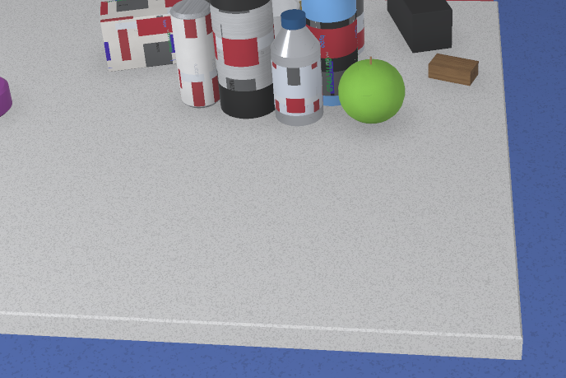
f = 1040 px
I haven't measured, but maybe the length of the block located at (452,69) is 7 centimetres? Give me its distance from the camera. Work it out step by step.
Physical span ≈ 6.5 cm
Edge pixels: (428, 64), (477, 74)
Span in pixels = √((477 - 428)² + (74 - 64)²) = 50 px
Depth = focal length · physical span / span in pixels = 1040 · 6.5 / 50 = 135.2 cm
